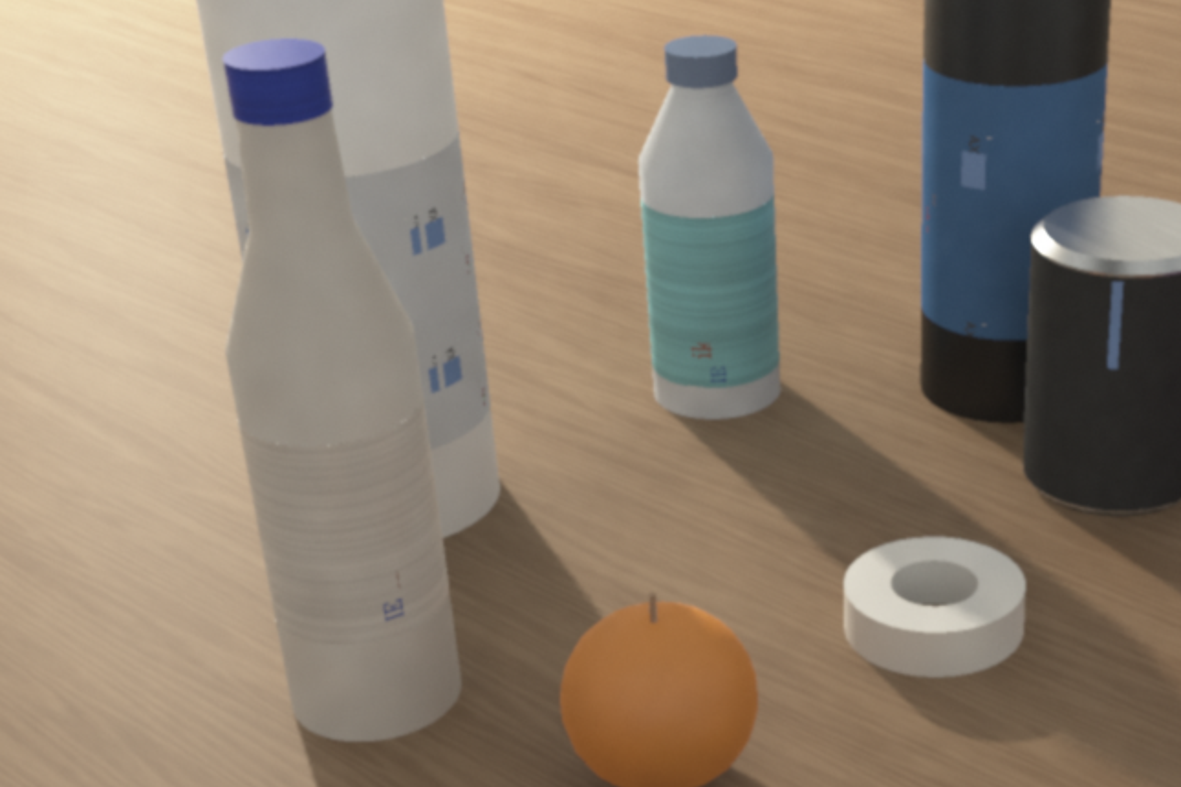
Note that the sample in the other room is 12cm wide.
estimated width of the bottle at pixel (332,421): 5.8cm.
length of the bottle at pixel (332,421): 23.5cm.
